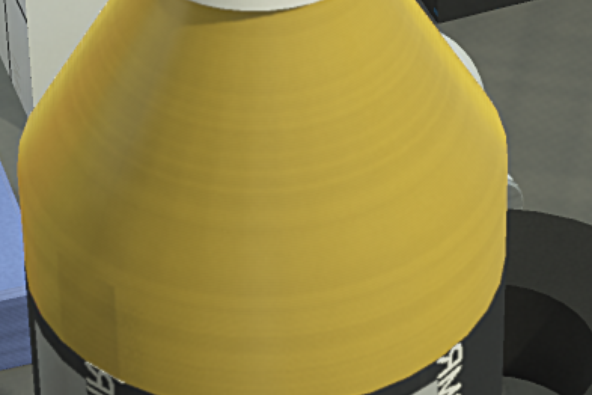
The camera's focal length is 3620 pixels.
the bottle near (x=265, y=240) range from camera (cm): 41.8
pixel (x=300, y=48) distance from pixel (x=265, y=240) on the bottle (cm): 2.3
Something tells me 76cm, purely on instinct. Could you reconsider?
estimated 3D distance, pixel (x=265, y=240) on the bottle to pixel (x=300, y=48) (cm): 2.3
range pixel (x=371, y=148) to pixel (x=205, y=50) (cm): 2.3
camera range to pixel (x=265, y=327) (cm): 42.1
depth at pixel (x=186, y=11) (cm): 41.6
